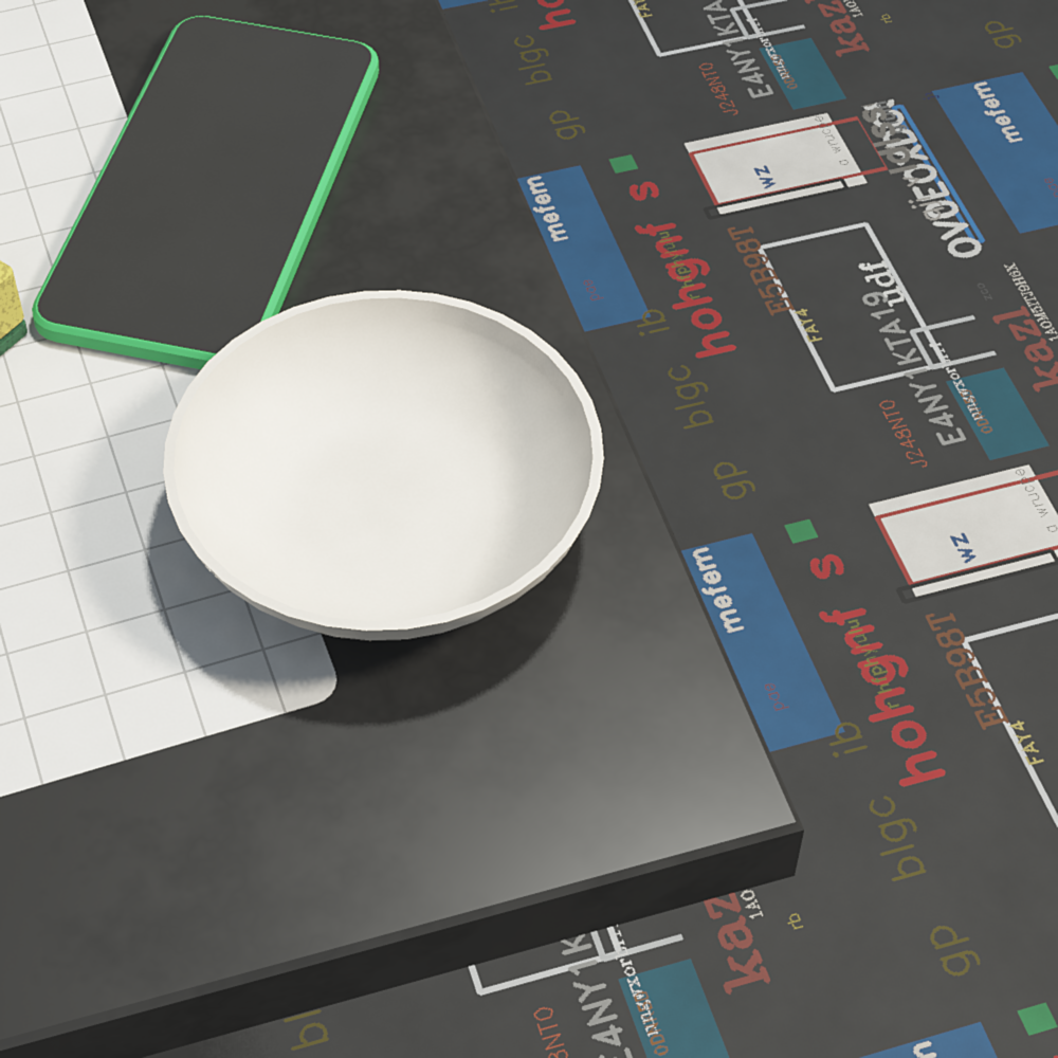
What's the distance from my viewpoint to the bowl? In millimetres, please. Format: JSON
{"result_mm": 688}

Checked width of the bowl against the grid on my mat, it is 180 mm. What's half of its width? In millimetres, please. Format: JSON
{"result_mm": 90}

